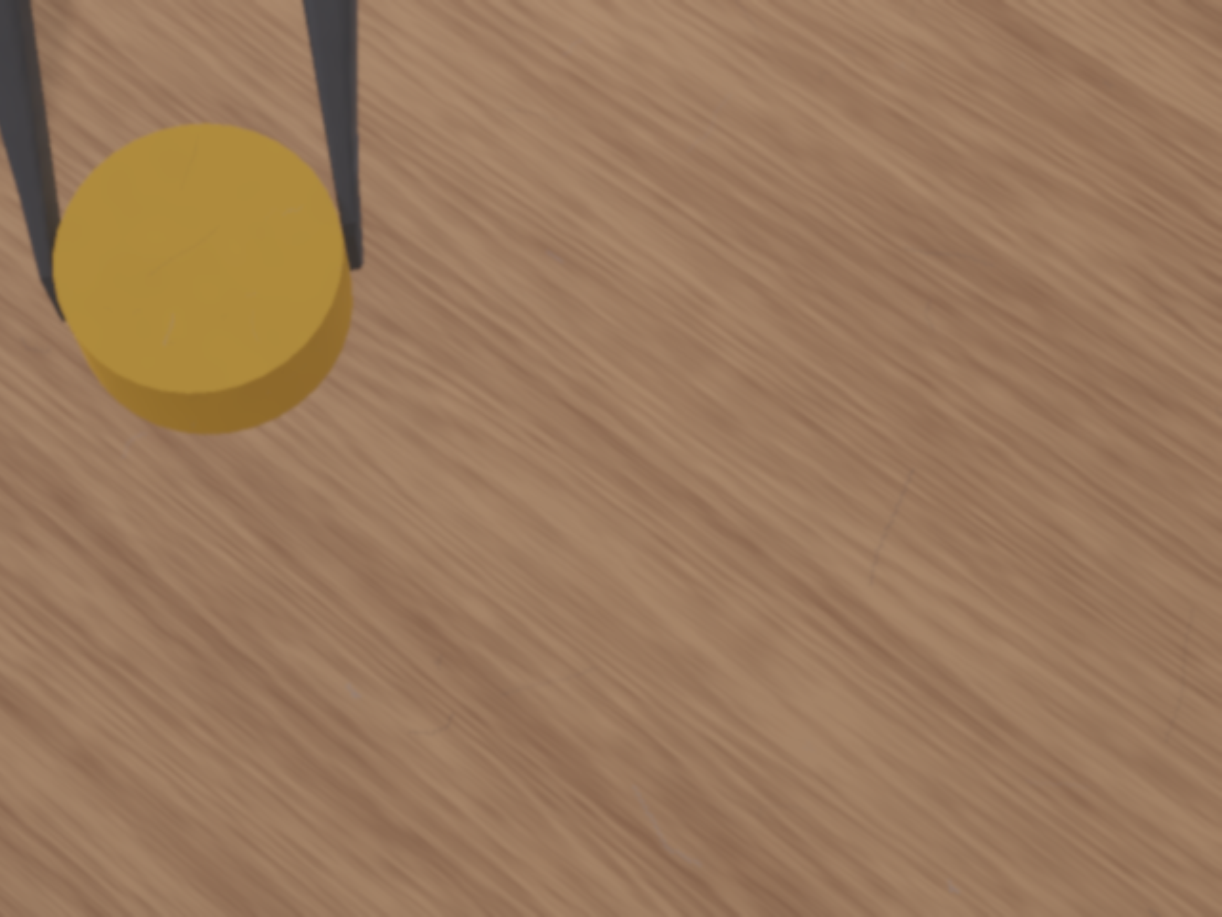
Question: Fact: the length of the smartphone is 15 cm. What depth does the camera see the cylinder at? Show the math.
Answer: Real span: about 4.5 cm
Edge pixels: (75, 335), (338, 222)
Span in pixels = sqrt((338 - 75)^2 + (335 - 222)^2) = 286 px
Focal length: about 2540 px
Distance from the camera = focal length * real span / span in pixels = 2540 * 4.5 / 286 = 40.0 cm
